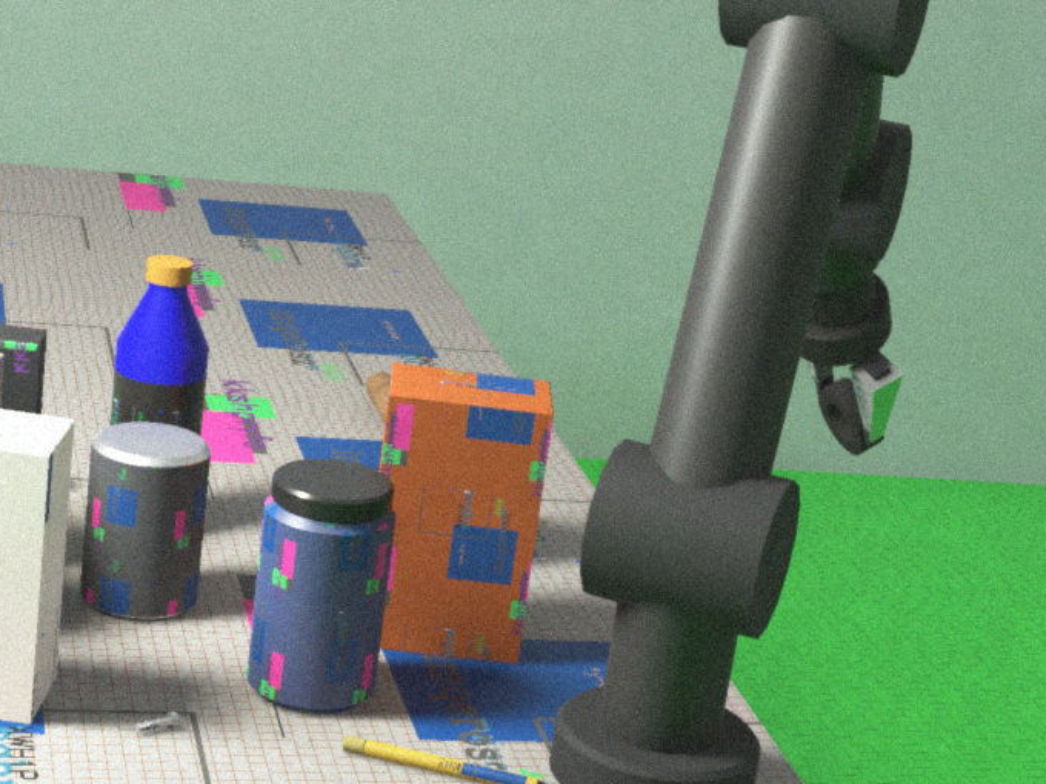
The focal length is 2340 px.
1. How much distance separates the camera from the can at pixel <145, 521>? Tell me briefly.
The can at pixel <145, 521> has a depth from the camera of 1.45 m.
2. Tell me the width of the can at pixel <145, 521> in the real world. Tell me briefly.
The can at pixel <145, 521> has a width of 0.07 m.
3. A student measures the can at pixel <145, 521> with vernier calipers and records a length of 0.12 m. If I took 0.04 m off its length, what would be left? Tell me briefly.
It works out to 0.08 m.
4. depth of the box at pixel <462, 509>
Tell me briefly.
The box at pixel <462, 509> sits 1.41 m from the camera.
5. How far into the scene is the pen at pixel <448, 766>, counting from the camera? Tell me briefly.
The pen at pixel <448, 766> sits 1.29 m from the camera.
